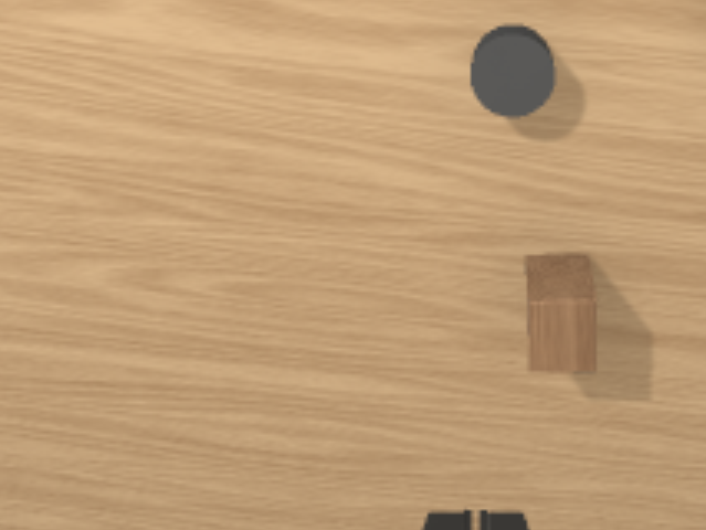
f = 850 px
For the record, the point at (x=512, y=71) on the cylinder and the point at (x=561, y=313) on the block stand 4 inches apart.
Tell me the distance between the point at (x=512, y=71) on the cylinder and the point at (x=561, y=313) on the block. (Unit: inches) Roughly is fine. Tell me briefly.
I'll go with the given 4 inches.
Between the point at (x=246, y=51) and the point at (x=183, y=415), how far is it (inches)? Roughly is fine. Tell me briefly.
It comes to 8 inches.
